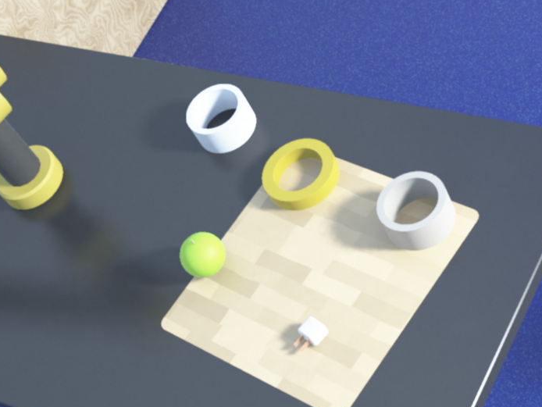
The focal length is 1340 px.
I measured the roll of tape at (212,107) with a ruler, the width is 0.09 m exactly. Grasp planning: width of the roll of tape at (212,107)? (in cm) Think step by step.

True span = 9.0 cm (your figure)
Answer: 9.0 cm
